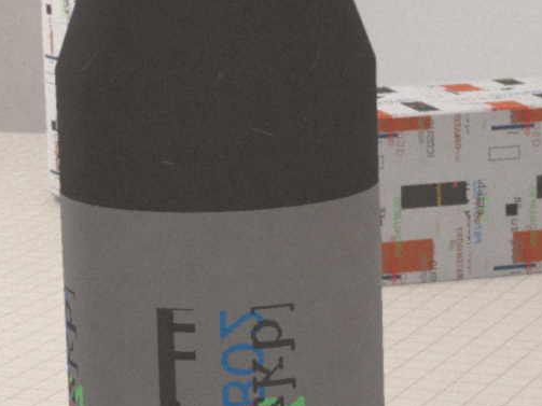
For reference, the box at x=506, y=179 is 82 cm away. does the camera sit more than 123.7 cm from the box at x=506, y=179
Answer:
no
